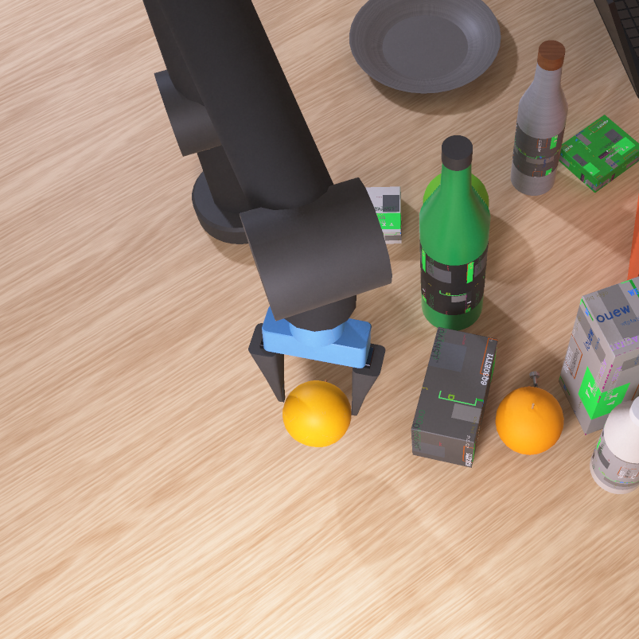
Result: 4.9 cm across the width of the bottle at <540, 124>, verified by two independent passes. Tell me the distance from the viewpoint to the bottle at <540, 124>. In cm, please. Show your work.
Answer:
True span ≈ 4.9 cm (from the question)
Edge pixels: (517, 113), (565, 121)
Span in the image = √((565 - 517)² + (121 - 113)²) = 49 px
Focal length ≈ 930 px
Depth = focal length × true span / span in the image = 930 × 4.9 / 49 = 93.0 cm
